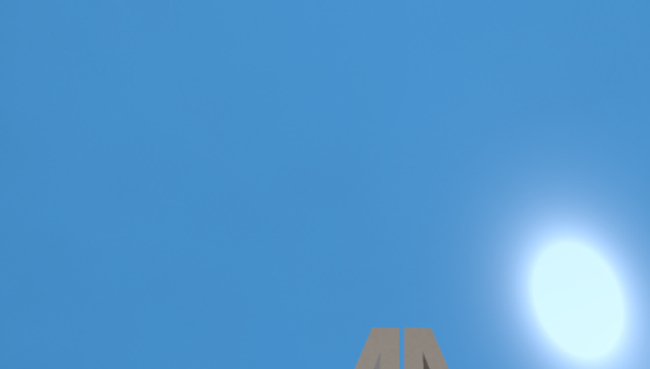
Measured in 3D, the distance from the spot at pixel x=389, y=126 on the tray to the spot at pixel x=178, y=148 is 4.9 centimetres.
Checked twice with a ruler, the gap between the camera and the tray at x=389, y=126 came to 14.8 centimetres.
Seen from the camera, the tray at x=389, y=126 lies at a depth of 14.8 centimetres.
